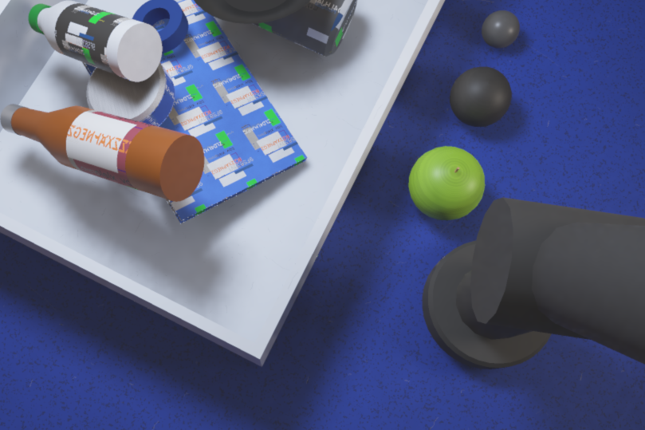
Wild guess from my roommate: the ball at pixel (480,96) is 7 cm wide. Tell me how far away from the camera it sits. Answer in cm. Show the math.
True size ~ 6.5 cm
Edges: (458, 118), (502, 74)
Size in the image = sqrt((502 - 458)**2 + (118 - 74)**2) = 62 px
Focal length ~ 650 px
Distance = focal length * true size / size in the image = 650 * 6.5 / 62 = 68.1 cm
